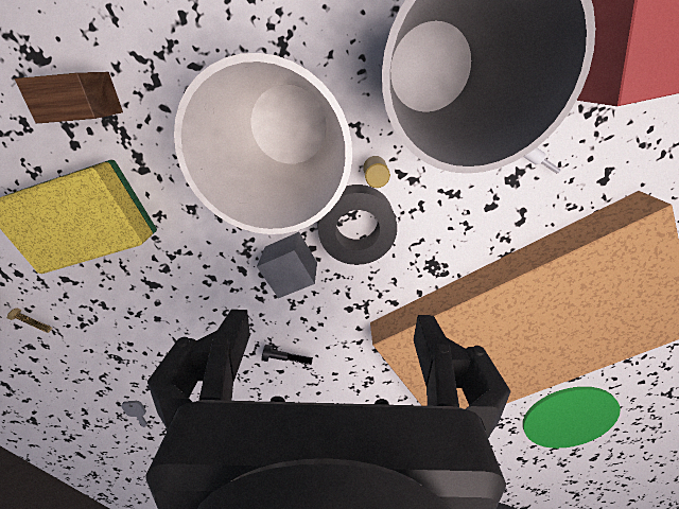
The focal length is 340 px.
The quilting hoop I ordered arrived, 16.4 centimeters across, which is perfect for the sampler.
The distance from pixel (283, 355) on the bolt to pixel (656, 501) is 54.5 centimeters.
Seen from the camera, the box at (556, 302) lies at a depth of 26.3 centimeters.
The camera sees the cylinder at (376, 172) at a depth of 22.2 centimeters.
